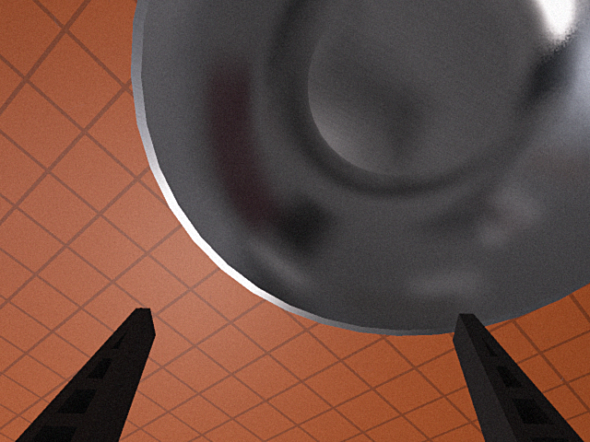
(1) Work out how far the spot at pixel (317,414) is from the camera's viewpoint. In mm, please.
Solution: 272 mm.
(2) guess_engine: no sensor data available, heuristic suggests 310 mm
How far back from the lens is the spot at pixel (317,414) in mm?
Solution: 272 mm.
